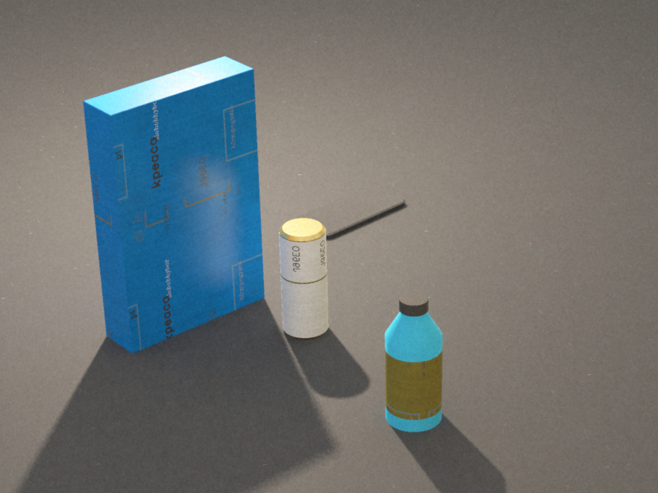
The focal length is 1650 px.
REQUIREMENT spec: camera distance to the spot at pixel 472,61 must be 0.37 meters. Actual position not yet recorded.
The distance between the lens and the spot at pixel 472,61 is 2.65 meters.
